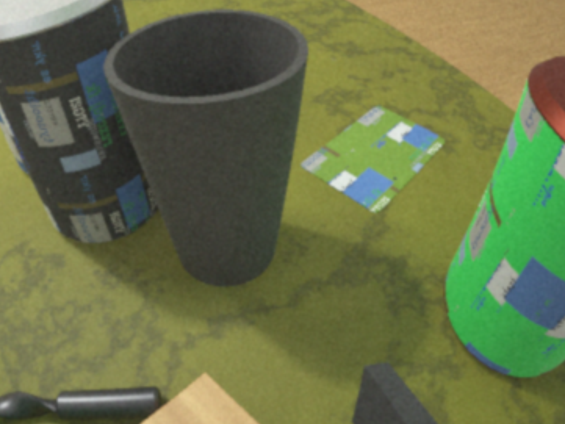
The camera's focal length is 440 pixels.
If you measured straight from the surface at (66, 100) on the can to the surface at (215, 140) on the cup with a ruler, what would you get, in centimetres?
That's roughly 6.7 centimetres.
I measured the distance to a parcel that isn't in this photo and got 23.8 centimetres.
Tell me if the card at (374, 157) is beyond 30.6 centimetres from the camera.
no
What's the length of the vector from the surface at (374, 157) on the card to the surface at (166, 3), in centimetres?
It's about 31.2 centimetres.
